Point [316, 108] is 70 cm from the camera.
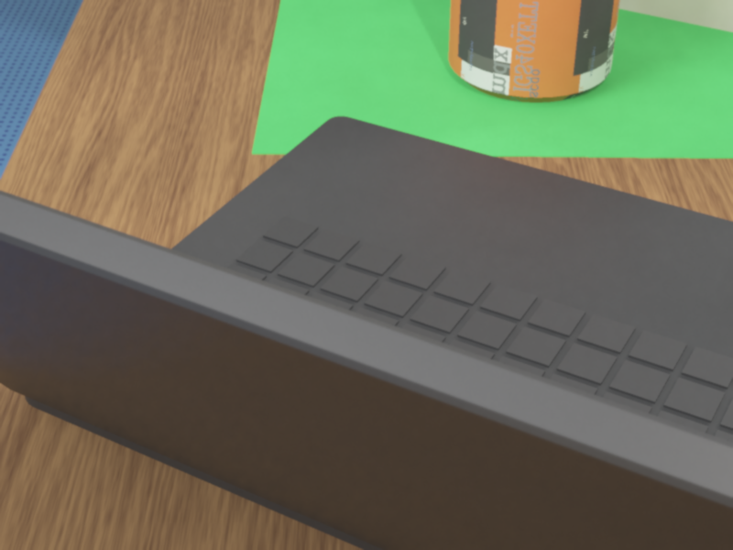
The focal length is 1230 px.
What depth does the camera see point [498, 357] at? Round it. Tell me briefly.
The z-distance from the camera to point [498, 357] is 50 cm.
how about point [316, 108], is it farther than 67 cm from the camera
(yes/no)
yes
